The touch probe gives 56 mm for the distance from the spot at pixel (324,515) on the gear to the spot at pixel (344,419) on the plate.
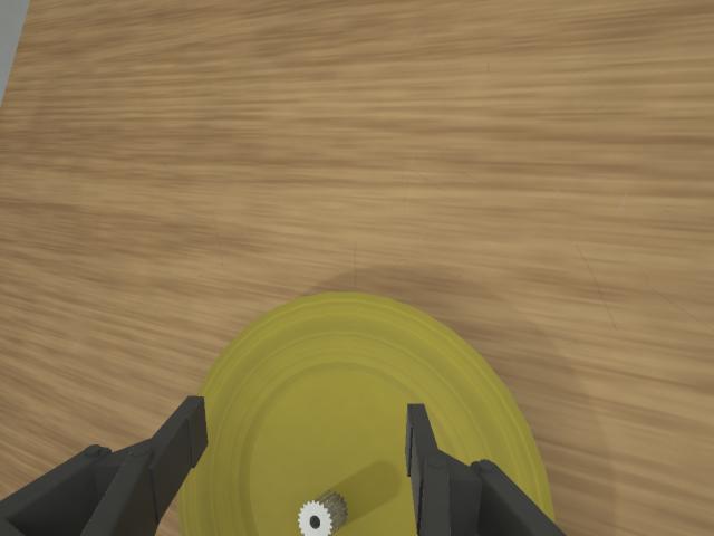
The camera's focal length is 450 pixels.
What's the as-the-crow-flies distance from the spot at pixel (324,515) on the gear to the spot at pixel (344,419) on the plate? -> 56 mm
